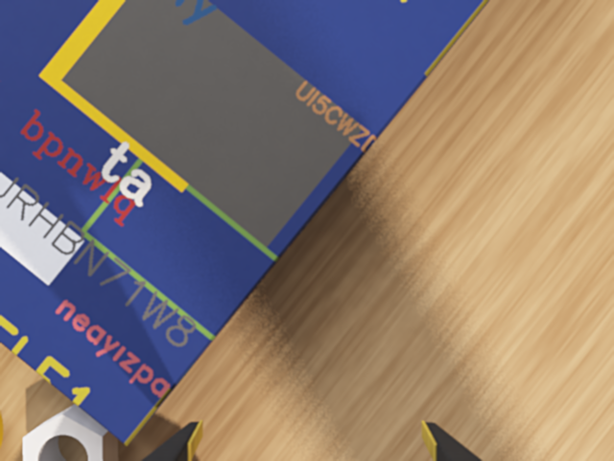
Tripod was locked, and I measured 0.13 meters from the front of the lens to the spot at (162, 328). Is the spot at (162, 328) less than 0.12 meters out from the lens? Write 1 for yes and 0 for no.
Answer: 0
